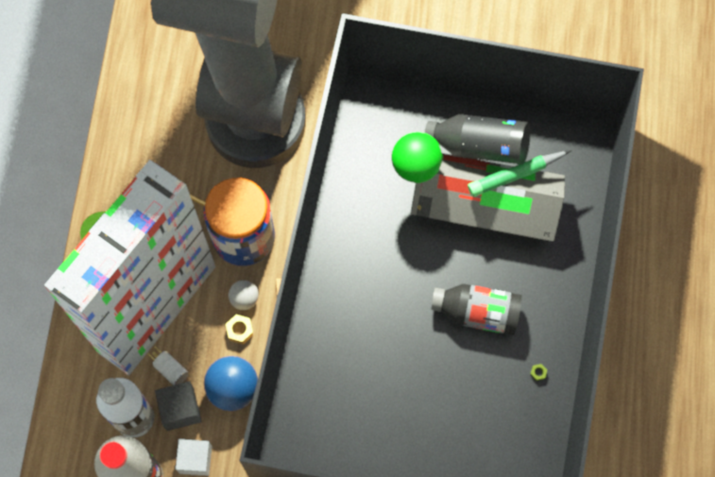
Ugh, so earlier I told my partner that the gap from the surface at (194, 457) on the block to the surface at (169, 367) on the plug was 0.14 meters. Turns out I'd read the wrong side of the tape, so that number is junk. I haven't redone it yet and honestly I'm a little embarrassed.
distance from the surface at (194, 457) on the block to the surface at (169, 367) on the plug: 0.12 meters
